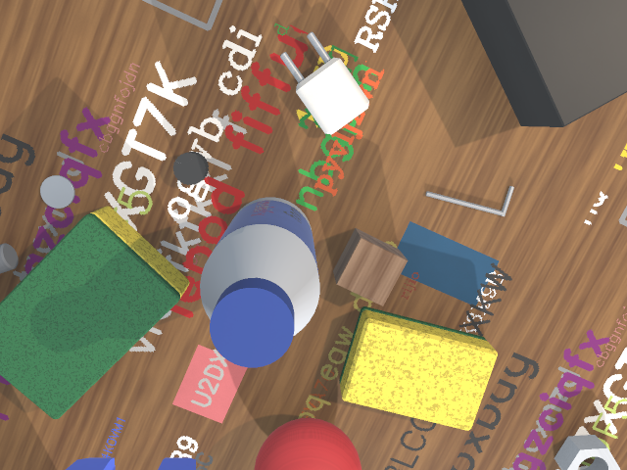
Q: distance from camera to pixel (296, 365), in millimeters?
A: 377 mm.
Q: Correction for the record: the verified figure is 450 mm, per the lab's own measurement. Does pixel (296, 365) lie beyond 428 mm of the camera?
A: Yes.
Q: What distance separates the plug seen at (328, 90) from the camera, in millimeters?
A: 392 mm.
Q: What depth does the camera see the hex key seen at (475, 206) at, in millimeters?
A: 426 mm.
